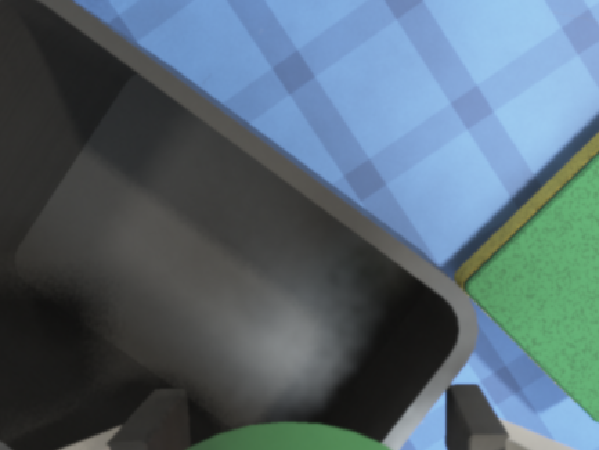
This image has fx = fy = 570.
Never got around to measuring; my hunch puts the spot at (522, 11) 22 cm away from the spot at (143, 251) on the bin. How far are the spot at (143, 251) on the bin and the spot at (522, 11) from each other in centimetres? About 16.2 cm
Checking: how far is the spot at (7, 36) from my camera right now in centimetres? About 14.9 cm
